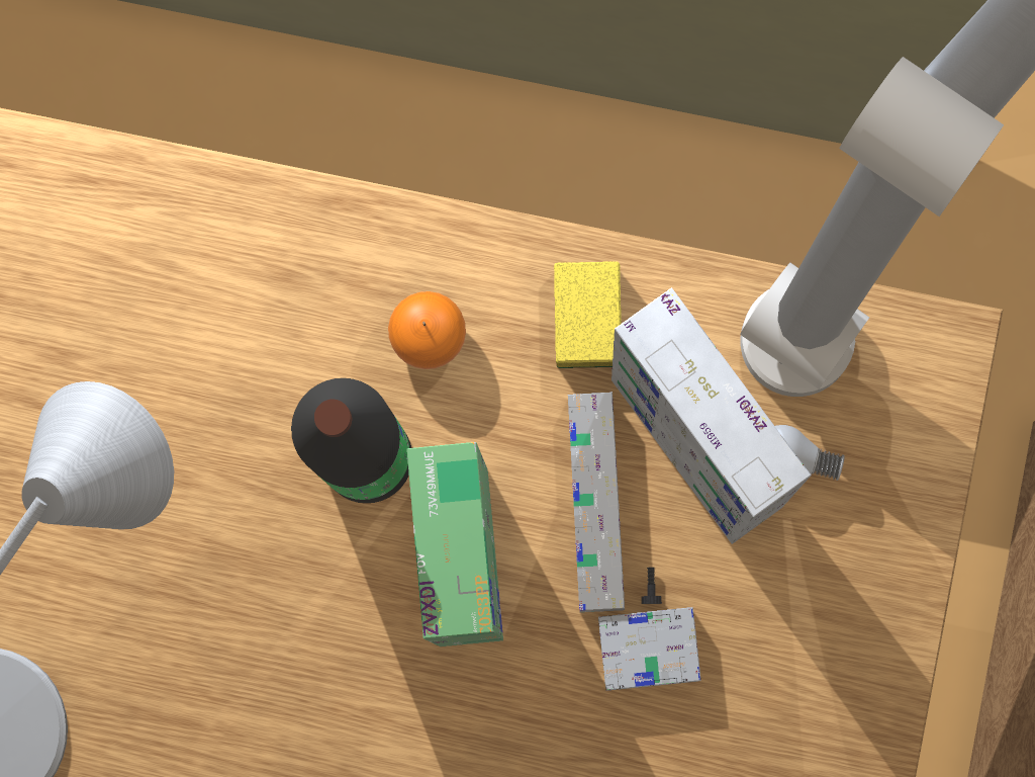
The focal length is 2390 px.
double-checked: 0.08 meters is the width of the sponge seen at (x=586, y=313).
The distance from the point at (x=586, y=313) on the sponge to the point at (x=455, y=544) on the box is 0.42 meters.
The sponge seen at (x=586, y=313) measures 0.08 meters across.
